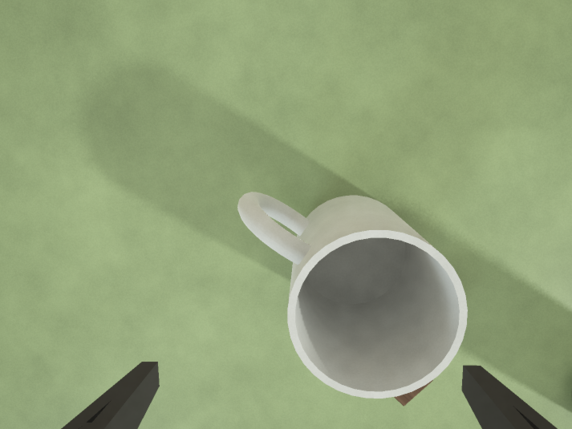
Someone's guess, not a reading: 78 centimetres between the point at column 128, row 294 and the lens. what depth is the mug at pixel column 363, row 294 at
27.1 centimetres

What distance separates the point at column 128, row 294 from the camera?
28.2 centimetres

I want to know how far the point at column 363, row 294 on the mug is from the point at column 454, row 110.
11.9 centimetres

